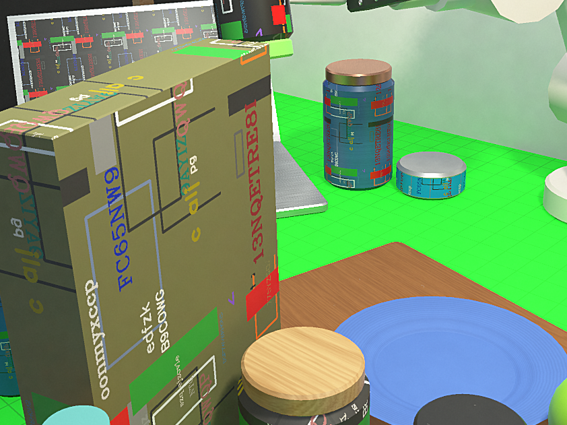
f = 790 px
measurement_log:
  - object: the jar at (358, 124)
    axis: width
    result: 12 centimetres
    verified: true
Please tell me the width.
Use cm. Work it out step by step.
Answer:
Actual size ≈ 12.0 cm, as given
There's nothing to calculate: the width is 12.0 cm.
